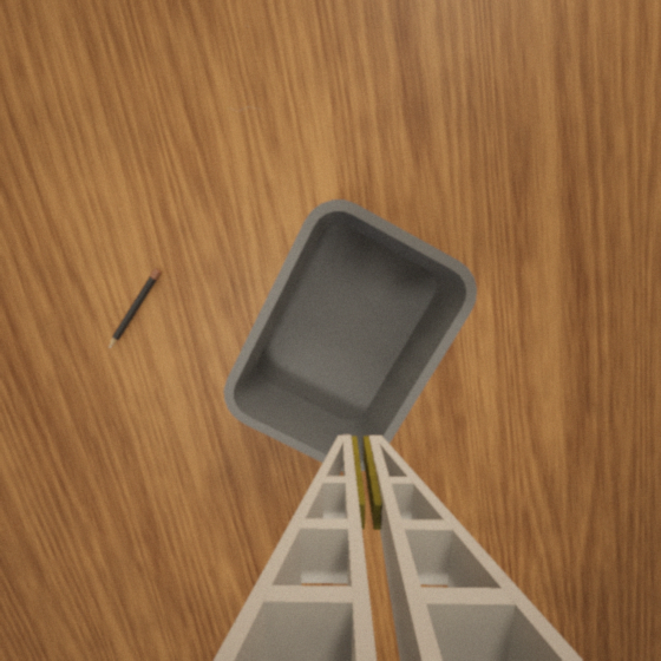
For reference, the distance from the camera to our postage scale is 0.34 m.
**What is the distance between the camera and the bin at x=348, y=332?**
about 0.31 m

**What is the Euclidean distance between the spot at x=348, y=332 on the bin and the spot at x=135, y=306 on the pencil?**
about 0.19 m

